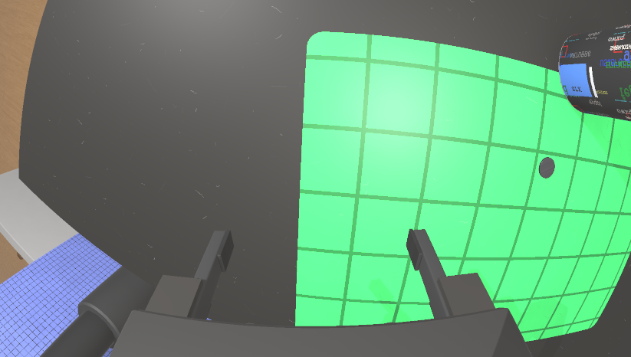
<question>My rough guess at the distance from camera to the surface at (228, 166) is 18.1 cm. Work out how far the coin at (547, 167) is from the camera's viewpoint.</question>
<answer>About 20.8 cm</answer>
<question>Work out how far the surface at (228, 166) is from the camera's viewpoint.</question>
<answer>About 24 cm</answer>
